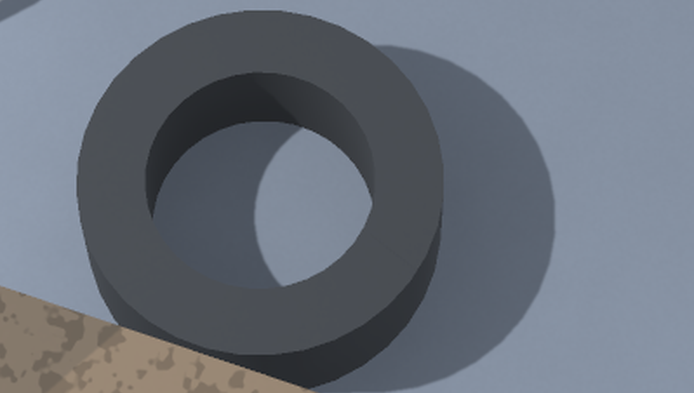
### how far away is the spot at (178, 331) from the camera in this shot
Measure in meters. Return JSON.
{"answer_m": 0.463}

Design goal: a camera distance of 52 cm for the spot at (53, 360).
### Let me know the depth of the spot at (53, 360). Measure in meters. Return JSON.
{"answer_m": 0.356}

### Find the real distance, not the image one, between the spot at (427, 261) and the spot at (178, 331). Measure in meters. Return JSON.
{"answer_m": 0.036}

